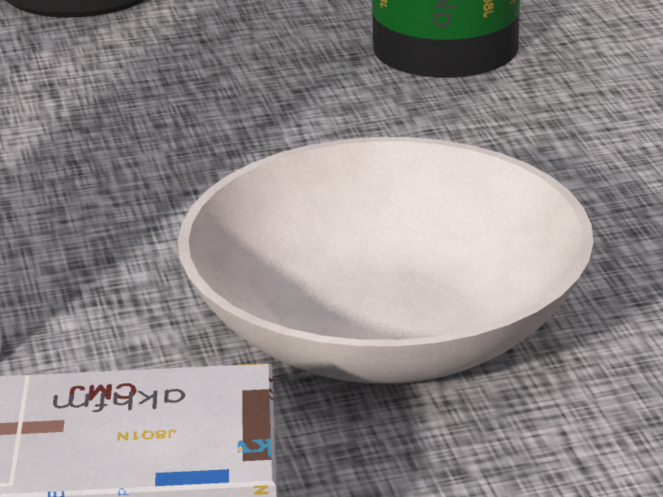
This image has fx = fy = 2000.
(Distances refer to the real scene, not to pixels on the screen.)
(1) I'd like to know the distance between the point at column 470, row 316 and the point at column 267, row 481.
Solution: 13.5 centimetres.
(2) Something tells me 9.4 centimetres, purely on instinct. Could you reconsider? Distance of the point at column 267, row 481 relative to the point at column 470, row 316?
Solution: 13.5 centimetres.
